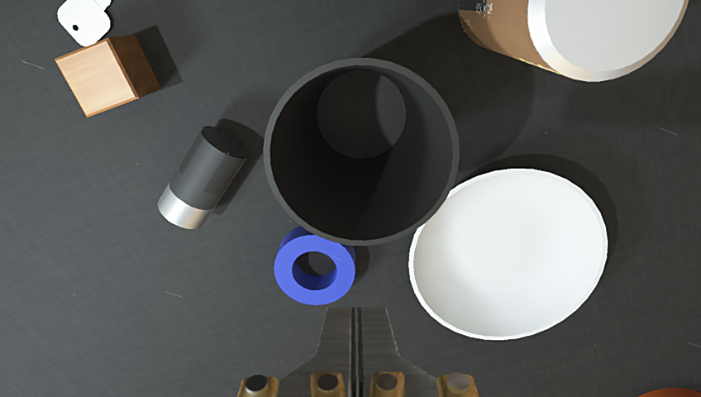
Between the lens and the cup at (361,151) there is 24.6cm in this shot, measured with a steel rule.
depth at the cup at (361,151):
24.6cm
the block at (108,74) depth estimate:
20.9cm
